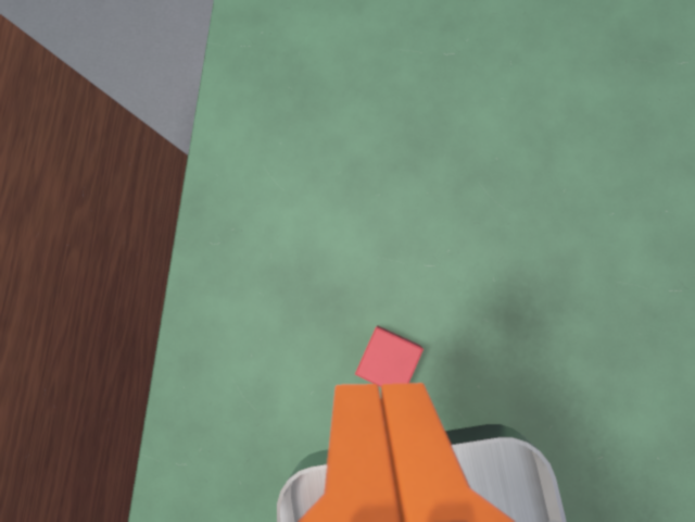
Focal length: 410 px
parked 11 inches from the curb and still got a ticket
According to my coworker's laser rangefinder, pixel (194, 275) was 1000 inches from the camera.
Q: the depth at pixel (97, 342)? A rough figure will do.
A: Somewhere near 28 inches.
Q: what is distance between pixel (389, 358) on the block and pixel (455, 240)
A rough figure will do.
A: Roughly 4 inches in a straight line.
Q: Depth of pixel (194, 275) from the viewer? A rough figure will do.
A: It looks closer to 12 inches, so I'd double-check that 1000 inches.
